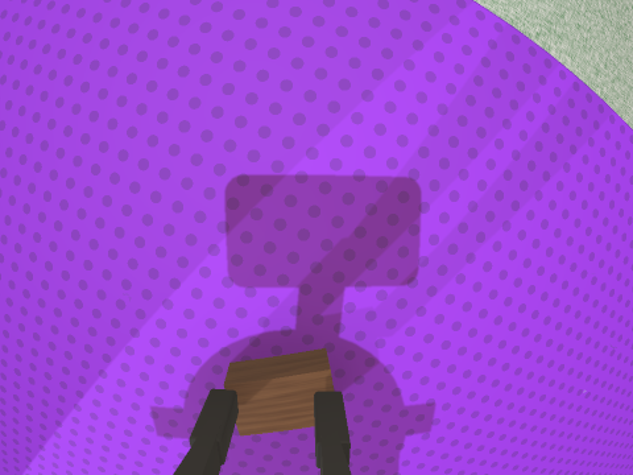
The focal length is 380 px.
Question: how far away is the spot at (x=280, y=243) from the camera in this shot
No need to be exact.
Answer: Estimated at 12 centimetres.

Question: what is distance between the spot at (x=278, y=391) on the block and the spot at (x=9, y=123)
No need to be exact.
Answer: That's roughly 14 centimetres.

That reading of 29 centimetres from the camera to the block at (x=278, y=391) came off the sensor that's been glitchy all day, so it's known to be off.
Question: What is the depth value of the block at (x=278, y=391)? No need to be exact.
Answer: Depth: 12 centimetres.

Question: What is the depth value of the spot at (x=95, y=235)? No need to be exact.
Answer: That's 12 centimetres.

